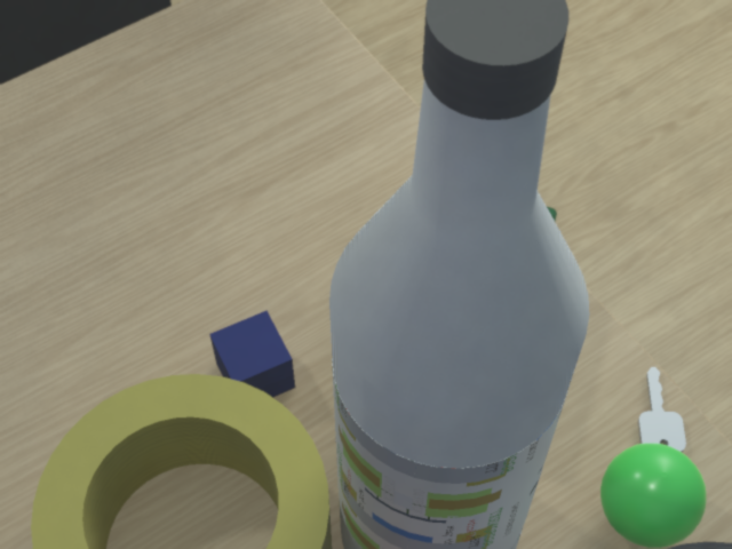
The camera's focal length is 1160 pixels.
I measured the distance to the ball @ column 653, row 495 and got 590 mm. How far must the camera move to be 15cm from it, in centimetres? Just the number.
44
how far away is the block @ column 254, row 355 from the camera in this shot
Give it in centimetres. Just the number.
65.2
